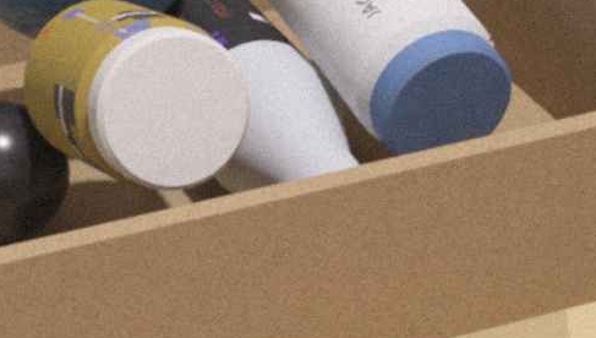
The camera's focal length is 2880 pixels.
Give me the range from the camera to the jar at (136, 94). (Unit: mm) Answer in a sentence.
The camera is 1031 millimeters from the jar at (136, 94).
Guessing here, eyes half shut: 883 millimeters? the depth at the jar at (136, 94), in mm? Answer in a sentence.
The depth is 1031 millimeters.
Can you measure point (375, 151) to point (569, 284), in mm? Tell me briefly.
About 144 millimeters, straight-line.
